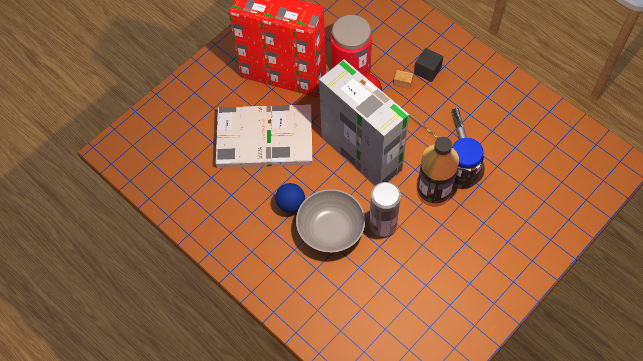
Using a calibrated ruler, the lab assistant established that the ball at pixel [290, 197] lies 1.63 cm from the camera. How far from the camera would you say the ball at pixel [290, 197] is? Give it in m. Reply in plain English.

It looks closer to 1.63 meters, so I'd double-check that 1.63 cm.

